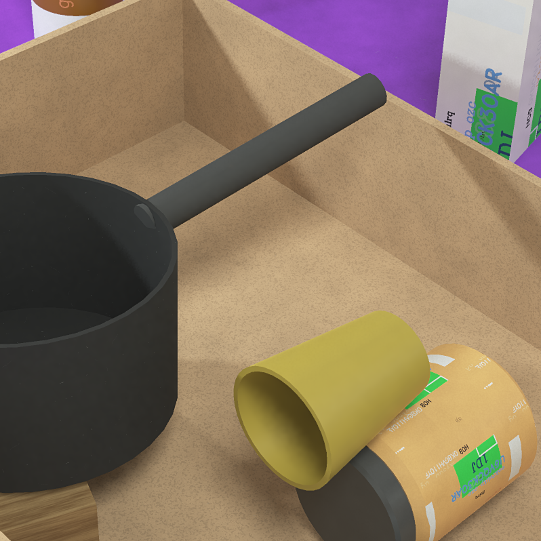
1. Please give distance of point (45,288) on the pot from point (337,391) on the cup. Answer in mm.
255 millimeters
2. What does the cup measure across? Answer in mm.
60 millimeters
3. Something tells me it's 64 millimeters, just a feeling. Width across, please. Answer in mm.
60 millimeters
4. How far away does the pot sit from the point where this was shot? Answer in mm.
910 millimeters
